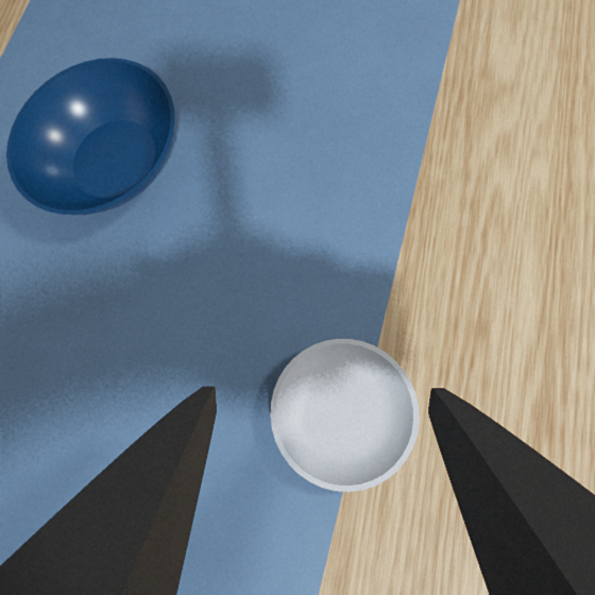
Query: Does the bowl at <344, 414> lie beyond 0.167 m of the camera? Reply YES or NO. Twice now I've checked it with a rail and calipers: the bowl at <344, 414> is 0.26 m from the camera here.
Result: YES
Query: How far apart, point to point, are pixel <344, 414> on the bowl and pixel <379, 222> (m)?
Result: 0.127
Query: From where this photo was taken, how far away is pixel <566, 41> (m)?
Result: 0.31
